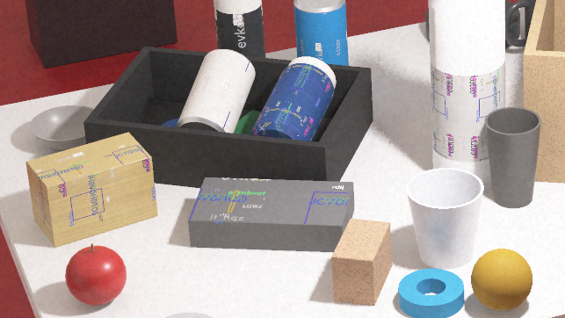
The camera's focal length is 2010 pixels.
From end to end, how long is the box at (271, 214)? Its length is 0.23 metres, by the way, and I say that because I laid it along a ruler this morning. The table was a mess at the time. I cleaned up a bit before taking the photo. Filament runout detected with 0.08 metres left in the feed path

0.23 metres

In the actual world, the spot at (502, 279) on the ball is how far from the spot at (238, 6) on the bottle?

about 0.78 metres

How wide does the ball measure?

about 0.08 metres

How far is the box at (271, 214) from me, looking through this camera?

about 2.88 metres

